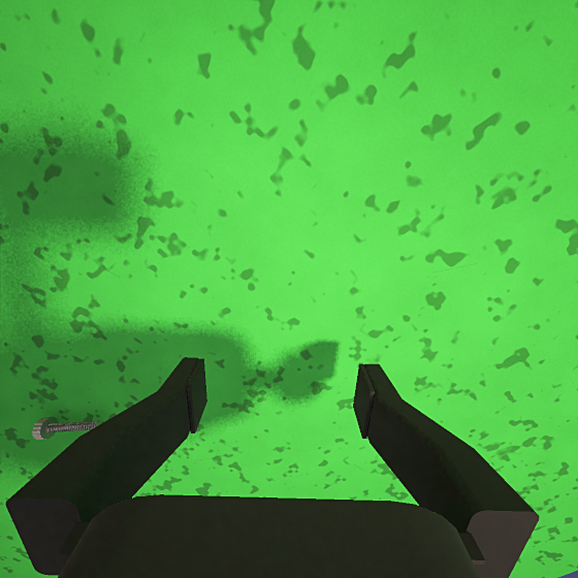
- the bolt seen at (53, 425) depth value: 6 in
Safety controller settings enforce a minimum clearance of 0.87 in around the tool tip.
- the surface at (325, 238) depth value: 5 in
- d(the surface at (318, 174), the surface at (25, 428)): 9 in
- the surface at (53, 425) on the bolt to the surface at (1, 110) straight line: 6 in
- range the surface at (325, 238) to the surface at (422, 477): 4 in
